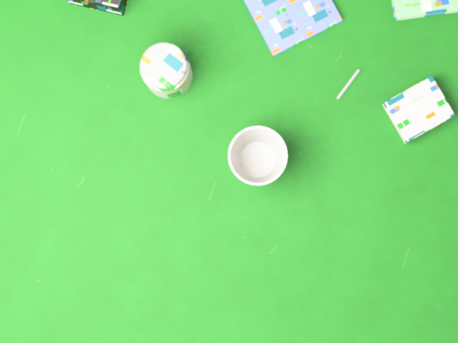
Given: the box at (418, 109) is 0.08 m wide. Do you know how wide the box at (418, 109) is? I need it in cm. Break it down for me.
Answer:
Physical size = 8.0 cm (from the question)
So the width is 8.0 cm.
